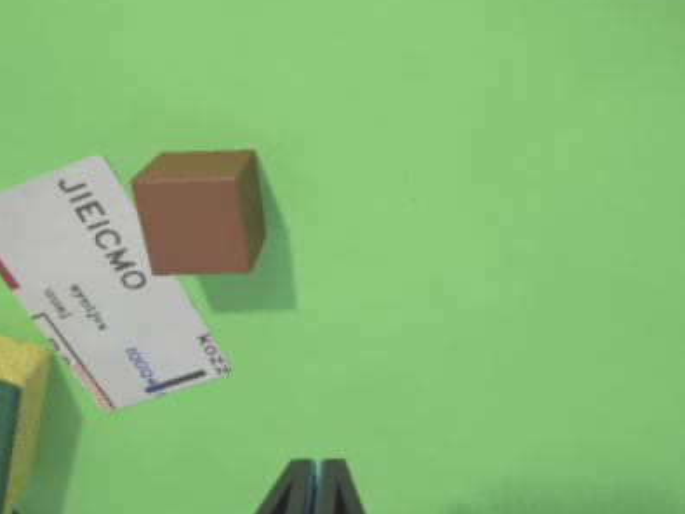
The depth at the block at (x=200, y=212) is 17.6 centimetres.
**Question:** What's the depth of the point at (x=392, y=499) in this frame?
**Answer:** 26.3 centimetres

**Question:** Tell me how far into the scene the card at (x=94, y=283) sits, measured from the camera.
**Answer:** 22.1 centimetres

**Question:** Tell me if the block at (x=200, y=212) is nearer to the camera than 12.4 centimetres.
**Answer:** Nope

